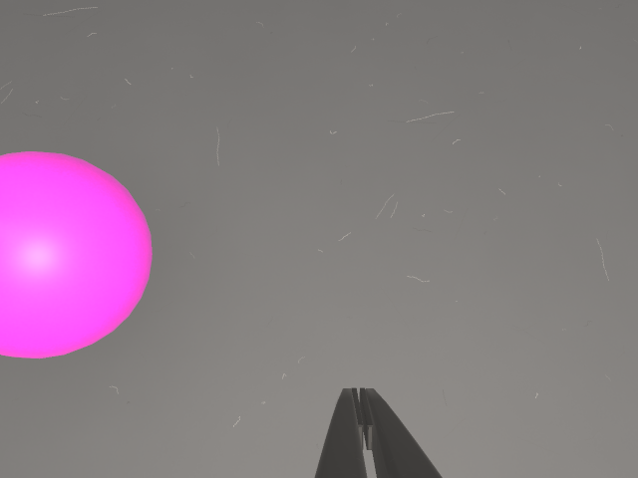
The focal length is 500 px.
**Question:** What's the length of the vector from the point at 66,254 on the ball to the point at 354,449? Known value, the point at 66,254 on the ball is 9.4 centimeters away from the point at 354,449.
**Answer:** 9.4 centimeters

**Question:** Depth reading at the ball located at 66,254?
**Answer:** 13.6 centimeters

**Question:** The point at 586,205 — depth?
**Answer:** 22.4 centimeters

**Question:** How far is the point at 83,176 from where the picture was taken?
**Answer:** 14.9 centimeters

